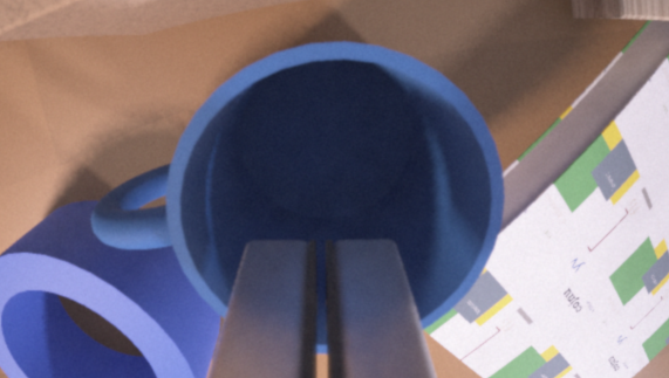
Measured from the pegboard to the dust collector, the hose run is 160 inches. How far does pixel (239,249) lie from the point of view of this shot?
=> The range from the camera to pixel (239,249) is 4.2 inches.
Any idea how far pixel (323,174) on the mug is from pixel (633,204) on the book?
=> The distance from pixel (323,174) on the mug to pixel (633,204) on the book is 5.1 inches.
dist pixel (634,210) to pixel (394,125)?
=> Between pixel (634,210) and pixel (394,125), the distance is 4.3 inches.
